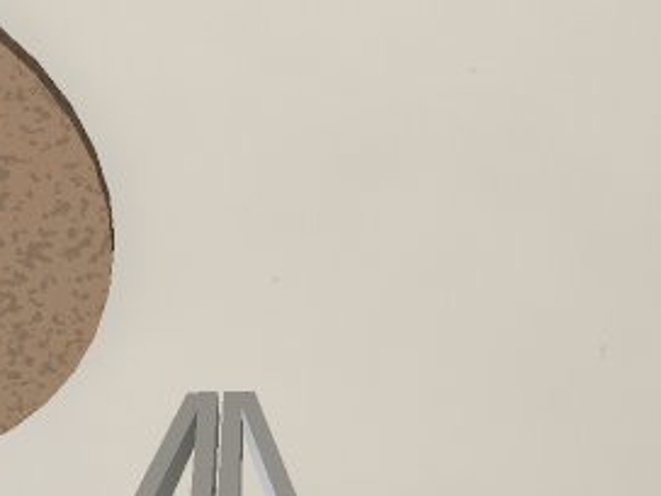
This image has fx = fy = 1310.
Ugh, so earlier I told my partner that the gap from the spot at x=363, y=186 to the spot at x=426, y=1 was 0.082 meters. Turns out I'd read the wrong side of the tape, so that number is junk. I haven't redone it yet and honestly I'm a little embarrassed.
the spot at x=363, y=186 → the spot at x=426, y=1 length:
0.032 meters.
